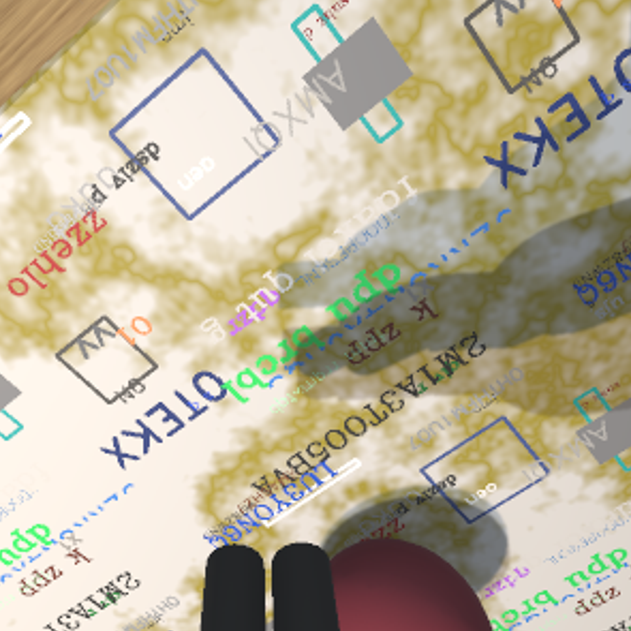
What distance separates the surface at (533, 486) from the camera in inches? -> 9.3 in.
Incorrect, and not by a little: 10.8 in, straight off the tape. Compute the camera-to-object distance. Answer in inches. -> 10.8 in.
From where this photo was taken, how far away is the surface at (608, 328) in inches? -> 9.5 in.
